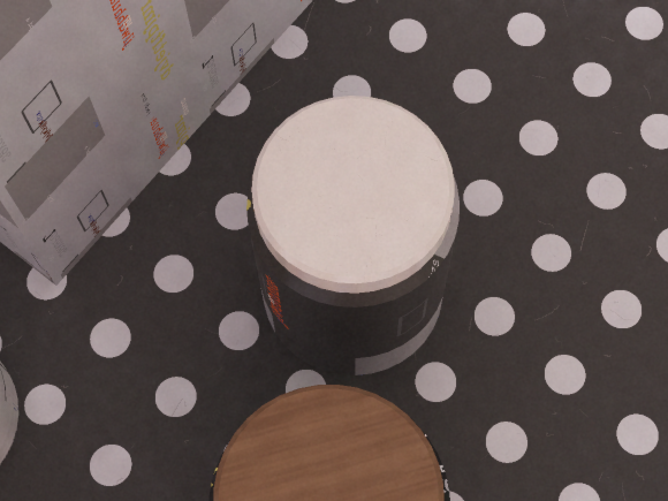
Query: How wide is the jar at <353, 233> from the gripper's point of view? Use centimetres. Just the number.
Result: 7.8
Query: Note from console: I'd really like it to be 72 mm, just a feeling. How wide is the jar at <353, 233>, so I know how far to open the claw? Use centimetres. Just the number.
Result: 7.8
